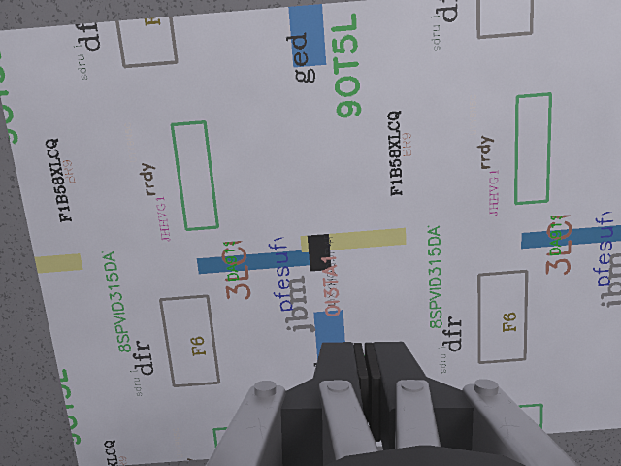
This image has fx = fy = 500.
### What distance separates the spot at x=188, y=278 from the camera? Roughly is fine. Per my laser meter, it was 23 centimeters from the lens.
The camera is separated from the spot at x=188, y=278 by 23 centimeters.

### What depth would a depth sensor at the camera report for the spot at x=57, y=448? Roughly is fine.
Along the camera's viewing axis, the spot at x=57, y=448 is 25 centimeters out.

